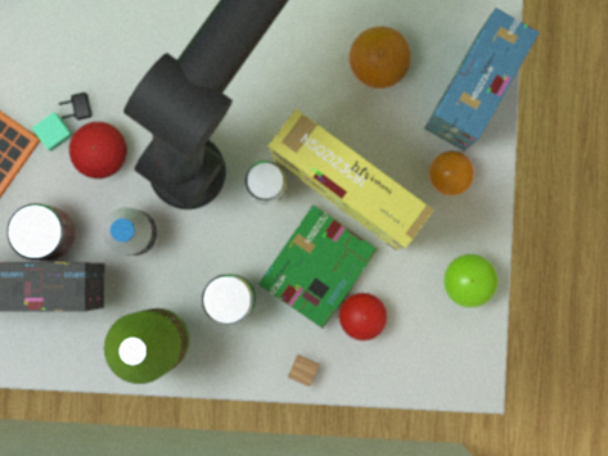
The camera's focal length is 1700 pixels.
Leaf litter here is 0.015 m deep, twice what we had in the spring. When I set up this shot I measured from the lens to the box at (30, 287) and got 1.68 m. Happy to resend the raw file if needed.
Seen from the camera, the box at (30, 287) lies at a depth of 1.68 m.
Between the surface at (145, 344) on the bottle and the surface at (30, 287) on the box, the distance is 0.16 m.
